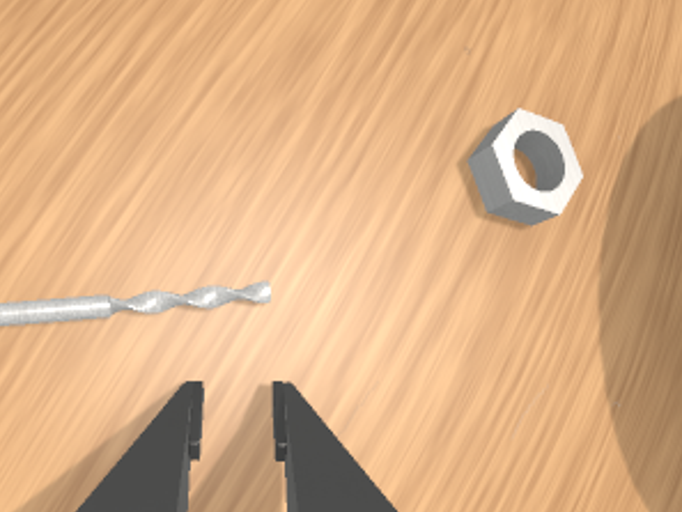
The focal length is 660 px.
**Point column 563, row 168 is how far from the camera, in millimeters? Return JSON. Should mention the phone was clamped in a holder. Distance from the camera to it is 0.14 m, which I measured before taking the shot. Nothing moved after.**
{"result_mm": 140}

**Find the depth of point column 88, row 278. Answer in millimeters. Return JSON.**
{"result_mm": 115}

